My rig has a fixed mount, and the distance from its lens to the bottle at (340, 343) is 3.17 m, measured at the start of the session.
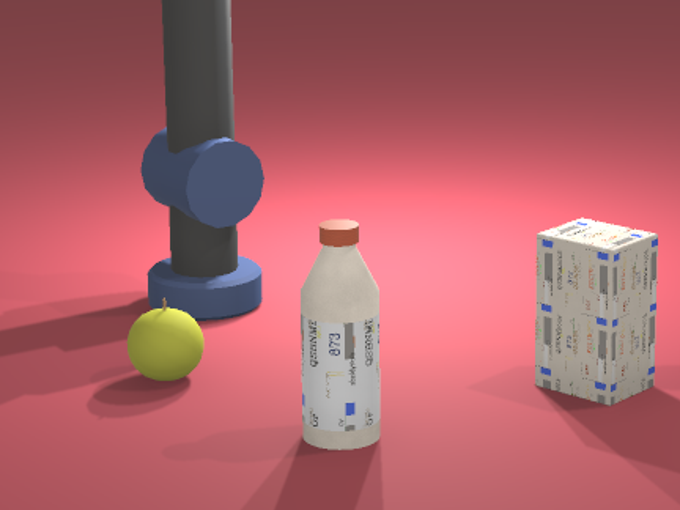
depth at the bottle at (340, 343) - 3.17 m.
